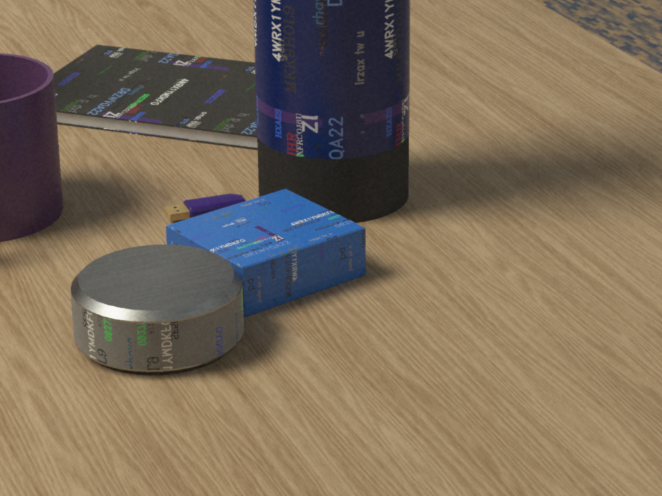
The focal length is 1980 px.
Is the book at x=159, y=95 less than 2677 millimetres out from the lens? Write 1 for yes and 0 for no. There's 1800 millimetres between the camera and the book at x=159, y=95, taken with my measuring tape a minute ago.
1.

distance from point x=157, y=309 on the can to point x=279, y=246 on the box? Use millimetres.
Around 142 millimetres.

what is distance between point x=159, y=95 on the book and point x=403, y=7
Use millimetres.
Around 350 millimetres.

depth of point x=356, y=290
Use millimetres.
Around 1451 millimetres.

